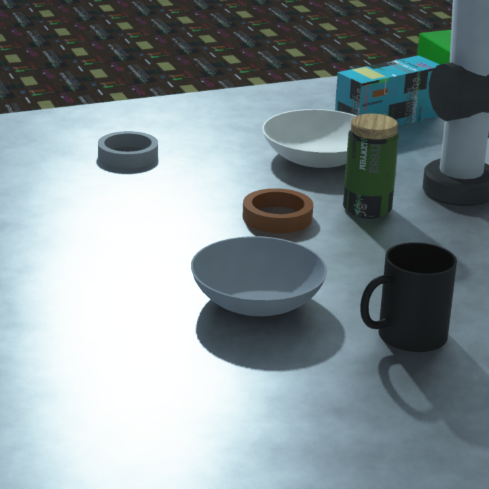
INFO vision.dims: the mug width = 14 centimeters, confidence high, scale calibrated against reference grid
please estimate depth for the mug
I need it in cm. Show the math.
Actual size ≈ 14.0 cm (as stated)
Edges: (364, 290), (451, 301)
Apparent size = √((451 − 364)² + (301 − 290)²) = 88 px
Focal length ≈ 1300 px
Depth = focal length × actual size ÷ apparent size = 1300 × 14.0 ÷ 88 = 206.8 cm
